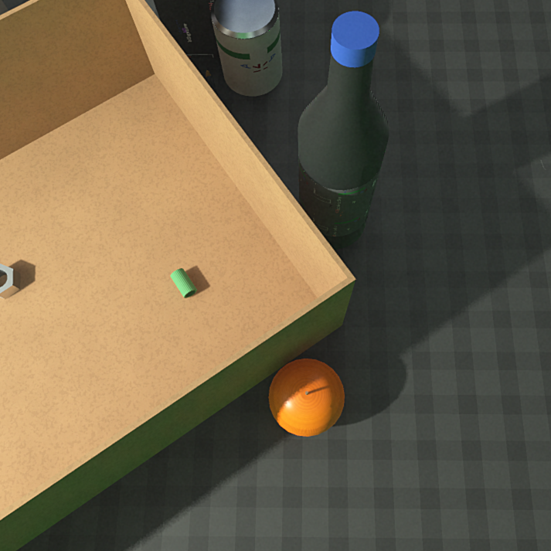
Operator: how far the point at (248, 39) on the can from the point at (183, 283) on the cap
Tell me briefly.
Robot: Roughly 270 mm.
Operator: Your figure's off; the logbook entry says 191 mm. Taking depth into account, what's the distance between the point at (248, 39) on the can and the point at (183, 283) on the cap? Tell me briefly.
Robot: Straight line: 191 mm.
